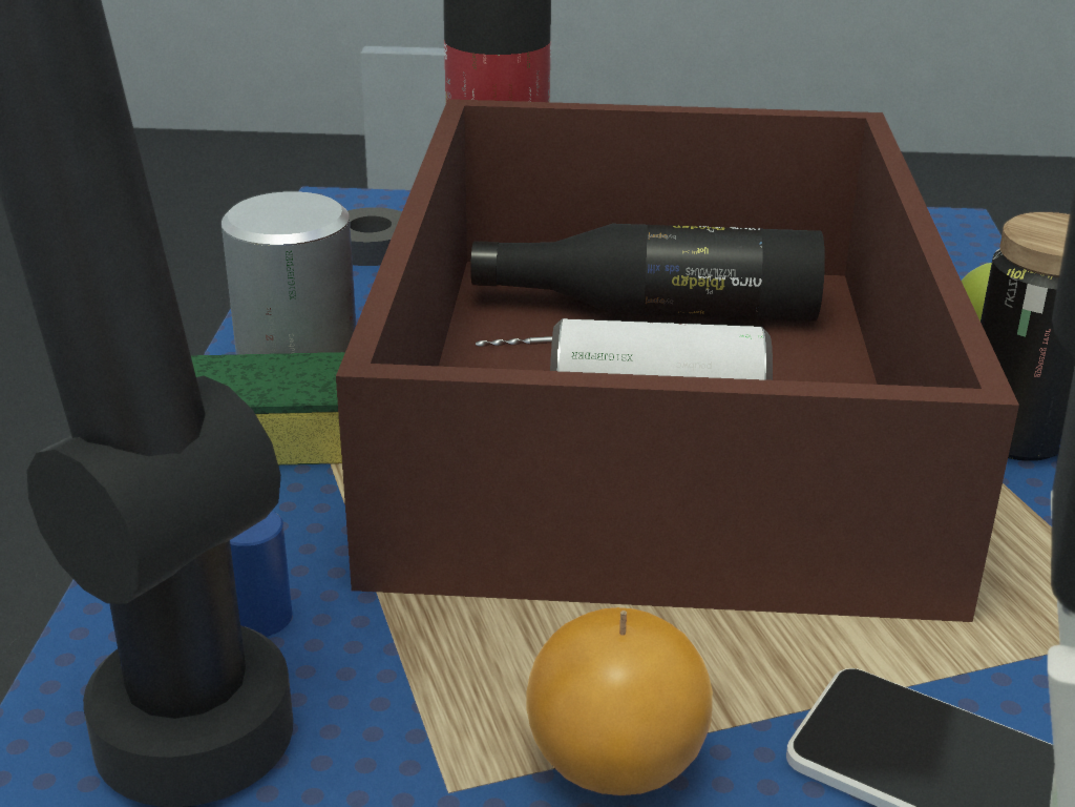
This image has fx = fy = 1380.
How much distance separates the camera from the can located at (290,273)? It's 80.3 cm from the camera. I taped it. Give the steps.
Distance ≈ 80.3 cm (as stated)
There's nothing to calculate: the depth is 80.3 cm.
